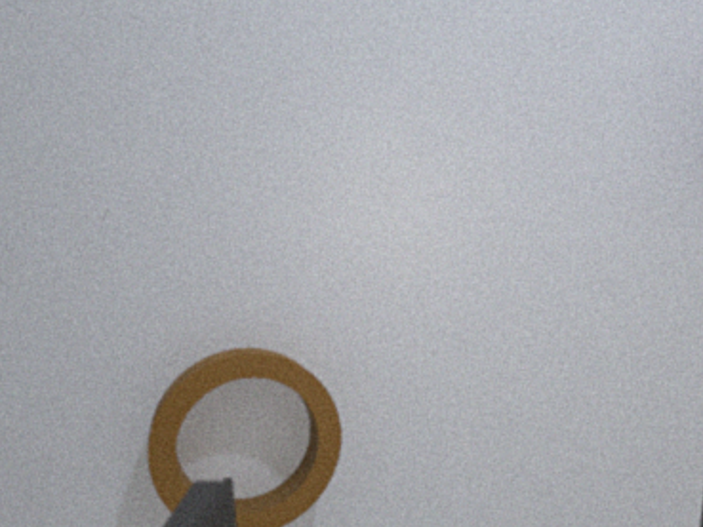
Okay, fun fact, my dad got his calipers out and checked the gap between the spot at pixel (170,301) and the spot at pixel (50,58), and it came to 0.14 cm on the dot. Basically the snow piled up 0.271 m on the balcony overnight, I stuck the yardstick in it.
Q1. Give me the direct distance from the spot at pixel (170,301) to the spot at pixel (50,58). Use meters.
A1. That 0.14 cm doesn't fit this picture. I'd estimate 0.135 m.

